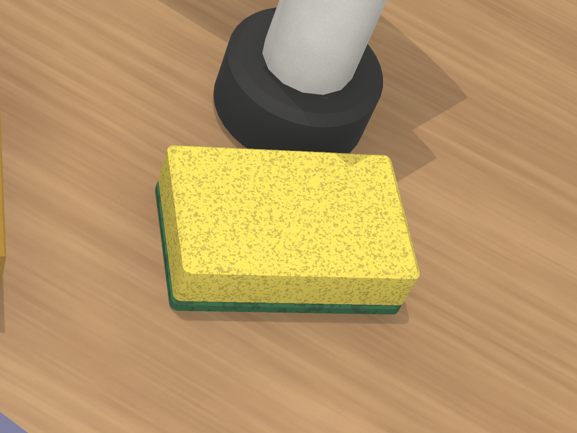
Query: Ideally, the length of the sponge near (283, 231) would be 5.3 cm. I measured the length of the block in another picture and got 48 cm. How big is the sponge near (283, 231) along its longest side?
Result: Approx. 10 cm
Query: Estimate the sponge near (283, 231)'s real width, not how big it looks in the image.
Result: Approx. 6.7 cm
